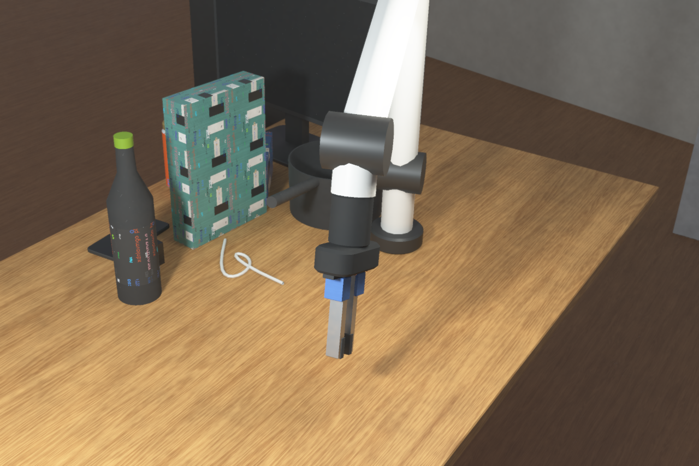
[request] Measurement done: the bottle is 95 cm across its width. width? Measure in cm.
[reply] It looks closer to 7 cm, so I'd double-check that 95 cm.
